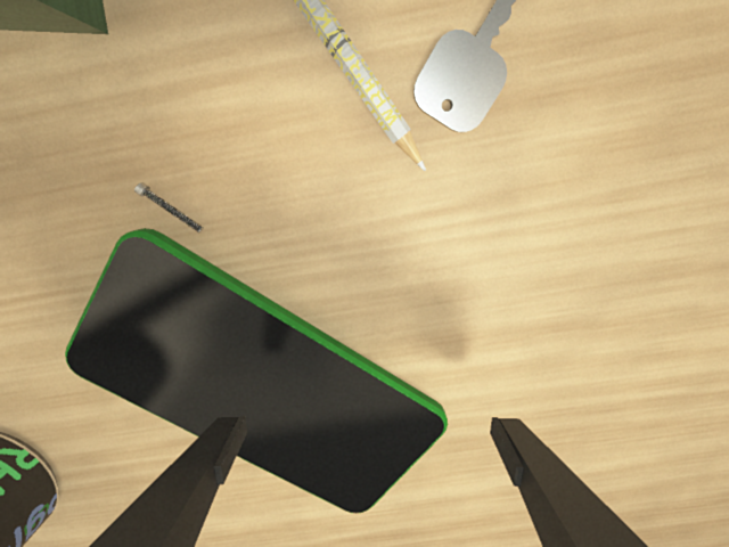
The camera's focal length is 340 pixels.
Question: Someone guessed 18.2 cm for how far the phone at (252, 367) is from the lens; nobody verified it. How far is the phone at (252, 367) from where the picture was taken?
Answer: around 14.3 cm

